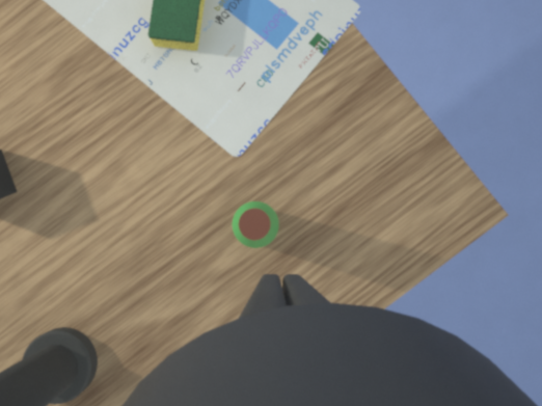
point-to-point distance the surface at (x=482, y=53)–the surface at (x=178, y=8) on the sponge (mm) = 1035
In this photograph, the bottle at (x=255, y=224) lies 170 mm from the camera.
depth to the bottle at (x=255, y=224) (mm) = 170
